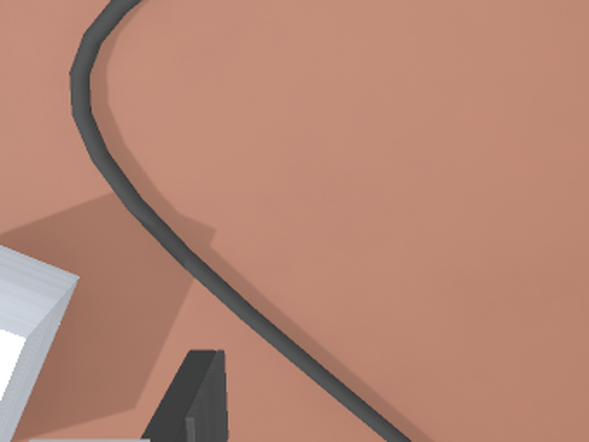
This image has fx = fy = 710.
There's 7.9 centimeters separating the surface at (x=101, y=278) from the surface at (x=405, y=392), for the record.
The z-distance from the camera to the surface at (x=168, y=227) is 16.8 centimeters.
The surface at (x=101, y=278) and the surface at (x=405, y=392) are 7.9 centimeters apart.
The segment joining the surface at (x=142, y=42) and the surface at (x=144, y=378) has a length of 8.2 centimeters.
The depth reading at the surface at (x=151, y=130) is 16.2 centimeters.
